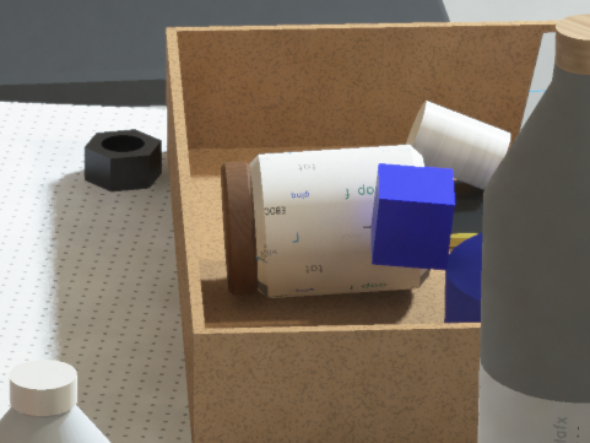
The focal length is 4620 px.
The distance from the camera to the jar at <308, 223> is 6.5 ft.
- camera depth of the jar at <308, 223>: 6.5 ft
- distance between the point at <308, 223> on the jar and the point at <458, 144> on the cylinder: 0.4 ft
